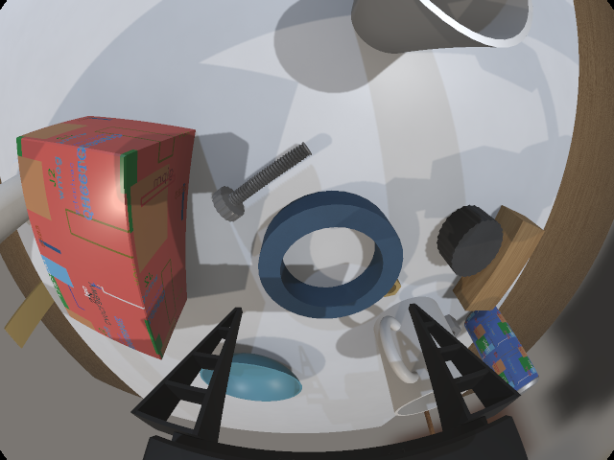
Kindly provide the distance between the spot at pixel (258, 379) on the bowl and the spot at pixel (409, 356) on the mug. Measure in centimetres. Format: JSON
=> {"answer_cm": 23.3}
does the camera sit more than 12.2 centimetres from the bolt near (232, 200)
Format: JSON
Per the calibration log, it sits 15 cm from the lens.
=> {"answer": true}
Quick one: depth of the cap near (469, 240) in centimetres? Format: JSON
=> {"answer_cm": 15.8}
